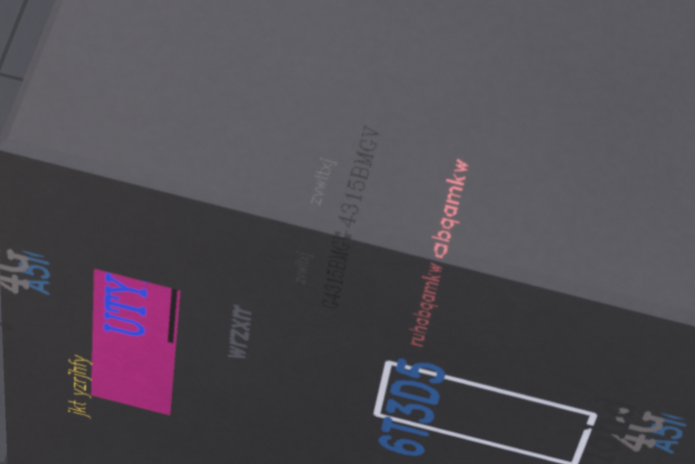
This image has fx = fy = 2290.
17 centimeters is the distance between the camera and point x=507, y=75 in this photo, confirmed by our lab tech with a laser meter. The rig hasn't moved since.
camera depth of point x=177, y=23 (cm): 16.9
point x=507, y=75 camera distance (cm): 17
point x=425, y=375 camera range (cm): 17.4
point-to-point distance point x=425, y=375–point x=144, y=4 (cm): 3.5
